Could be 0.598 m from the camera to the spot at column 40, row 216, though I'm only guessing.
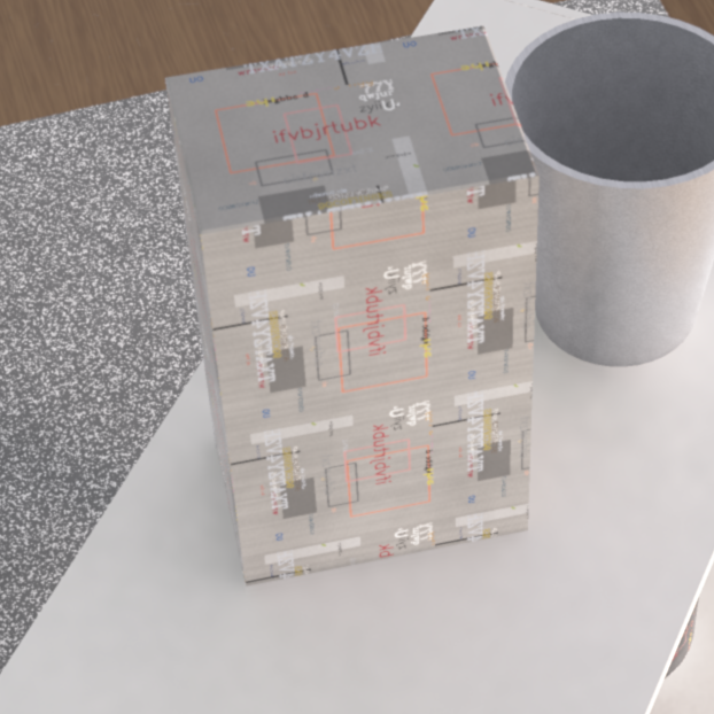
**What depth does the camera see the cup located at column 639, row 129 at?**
About 0.816 m.

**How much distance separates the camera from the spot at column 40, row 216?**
About 1.628 m.

